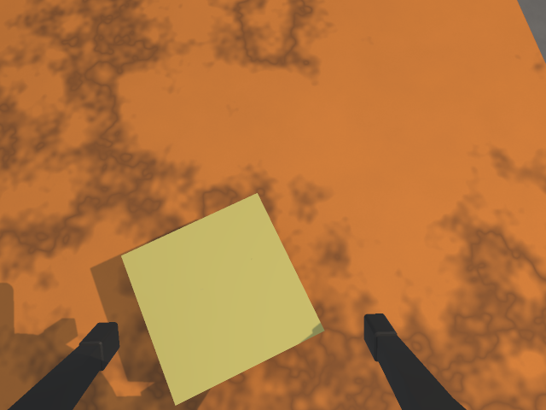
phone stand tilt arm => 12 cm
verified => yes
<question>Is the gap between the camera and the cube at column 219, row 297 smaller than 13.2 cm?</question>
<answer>No.</answer>
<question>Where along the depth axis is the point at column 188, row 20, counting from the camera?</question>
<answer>27.6 cm or so.</answer>
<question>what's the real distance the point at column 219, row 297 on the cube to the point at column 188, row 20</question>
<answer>roughly 20.1 cm</answer>
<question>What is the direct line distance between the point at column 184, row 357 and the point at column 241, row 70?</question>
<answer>They're about 18 cm apart.</answer>
